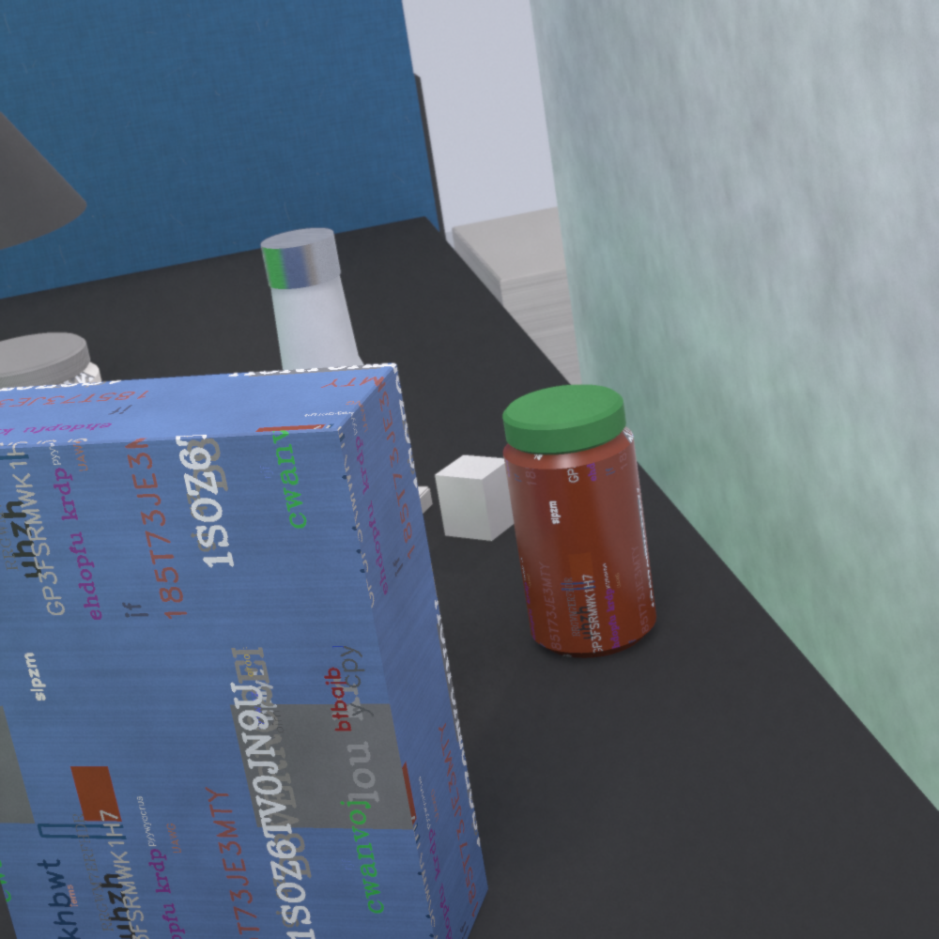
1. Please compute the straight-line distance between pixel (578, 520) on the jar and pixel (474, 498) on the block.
182 millimetres
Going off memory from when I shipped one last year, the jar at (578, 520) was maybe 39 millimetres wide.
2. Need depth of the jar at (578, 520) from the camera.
828 millimetres
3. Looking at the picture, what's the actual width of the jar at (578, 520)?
60 millimetres
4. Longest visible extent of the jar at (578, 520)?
129 millimetres
